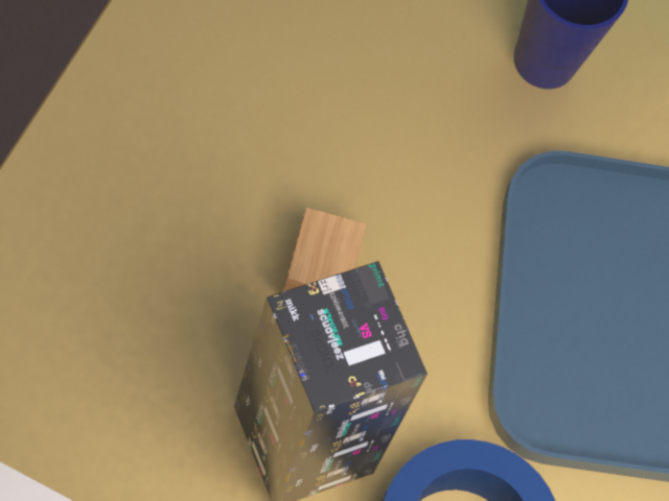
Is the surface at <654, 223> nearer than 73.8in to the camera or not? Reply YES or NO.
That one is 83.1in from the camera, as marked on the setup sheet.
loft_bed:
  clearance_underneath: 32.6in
NO

